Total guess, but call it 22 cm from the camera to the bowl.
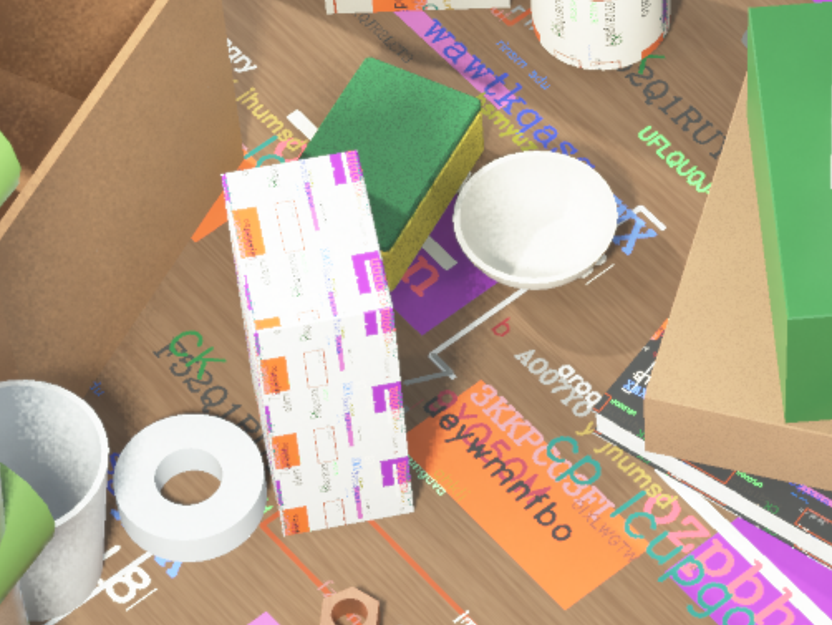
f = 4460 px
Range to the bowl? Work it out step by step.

Real size ≈ 7.8 cm
Opposite edges: (454, 220), (615, 220)
Size in the image = 615 - 454 = 161 px
Distance from the camera = focal length · real size / size in the image = 4460 · 7.8 / 161 = 216.1 cm
